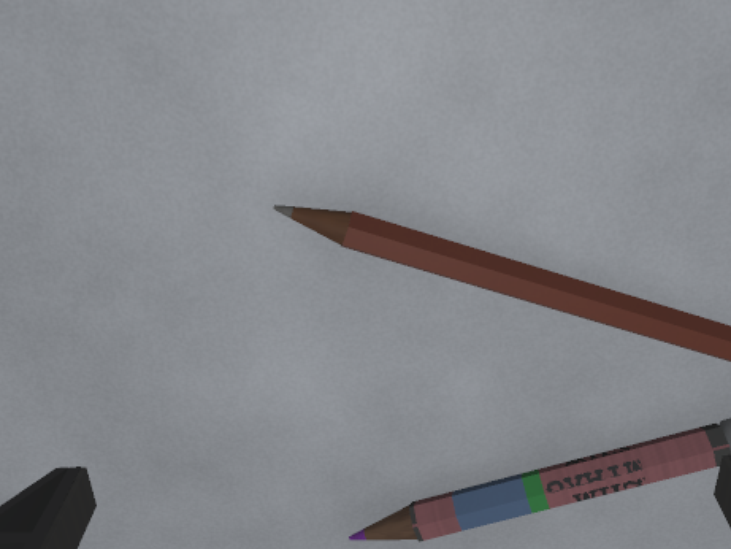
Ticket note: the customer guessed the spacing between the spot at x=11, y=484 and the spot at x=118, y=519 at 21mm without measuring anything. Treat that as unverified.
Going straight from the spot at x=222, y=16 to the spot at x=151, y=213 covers 37mm.
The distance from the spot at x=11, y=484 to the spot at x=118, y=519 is 23mm.
